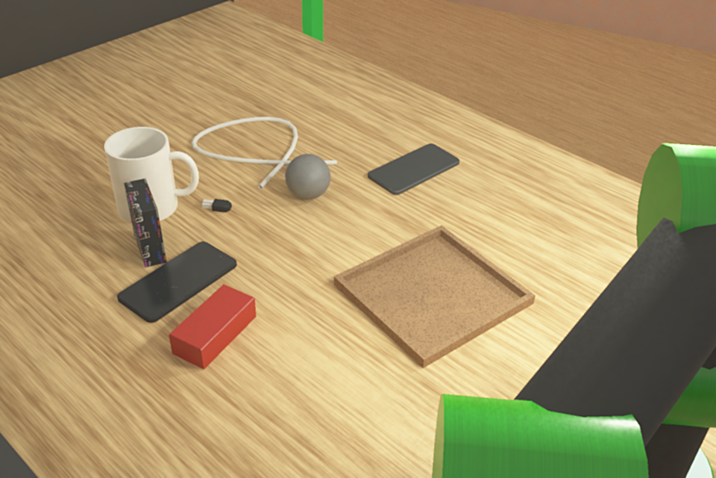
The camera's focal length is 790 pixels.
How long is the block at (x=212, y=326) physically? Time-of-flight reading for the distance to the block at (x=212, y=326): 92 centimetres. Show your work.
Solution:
Depth ≈ 92.0 cm (from the question)
Edges: (180, 357), (244, 293)
Apparent span = √((244 − 180)² + (357 − 293)²) = 91 px
Real span = depth × apparent span ÷ focal length = 92.0 × 91 ÷ 790 = 10.6 cm
